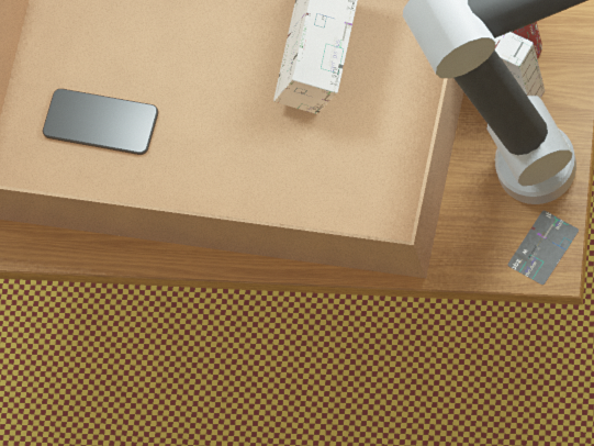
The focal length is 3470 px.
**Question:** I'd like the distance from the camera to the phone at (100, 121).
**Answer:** It's roughly 448 centimetres from the lens.

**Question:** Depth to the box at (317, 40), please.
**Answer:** Approximately 437 centimetres.

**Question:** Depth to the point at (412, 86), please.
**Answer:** 444 centimetres or so.

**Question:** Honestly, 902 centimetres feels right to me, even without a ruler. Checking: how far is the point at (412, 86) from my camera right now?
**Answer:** It's 444 centimetres away.

